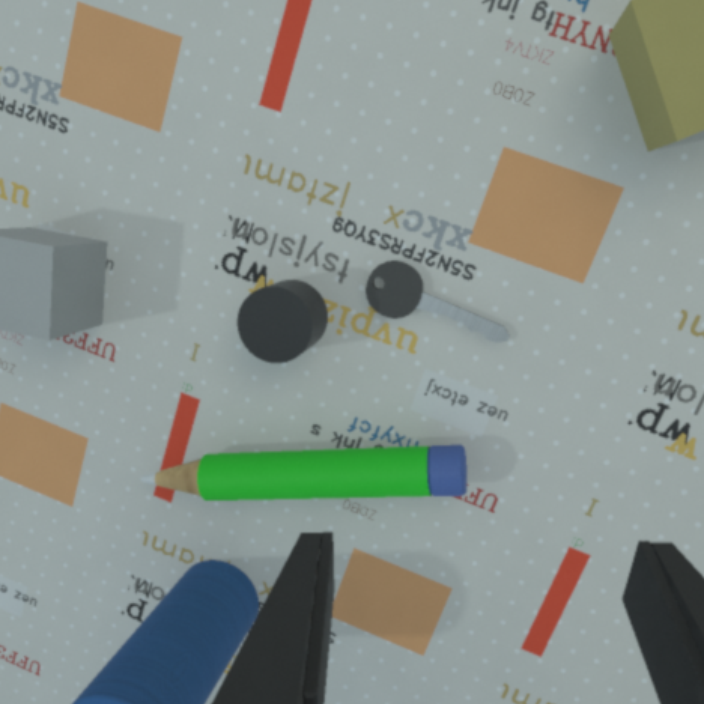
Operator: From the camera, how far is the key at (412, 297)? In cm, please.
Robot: 22.6 centimeters.
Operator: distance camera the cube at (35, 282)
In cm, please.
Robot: 22.3 centimeters.
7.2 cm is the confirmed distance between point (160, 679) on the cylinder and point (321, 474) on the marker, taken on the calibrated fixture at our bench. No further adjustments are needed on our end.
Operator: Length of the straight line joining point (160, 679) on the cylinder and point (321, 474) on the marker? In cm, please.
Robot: 7.2 centimeters.
